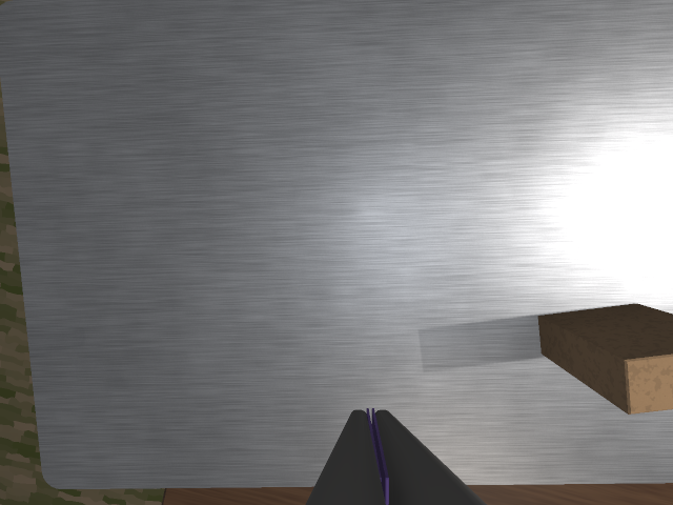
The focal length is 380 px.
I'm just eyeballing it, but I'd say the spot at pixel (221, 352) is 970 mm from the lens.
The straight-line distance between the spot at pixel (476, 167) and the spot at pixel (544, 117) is 53 mm.
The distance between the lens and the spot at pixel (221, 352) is 265 mm.
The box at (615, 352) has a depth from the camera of 185 mm.
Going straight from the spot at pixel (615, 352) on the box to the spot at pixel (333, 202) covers 174 mm.
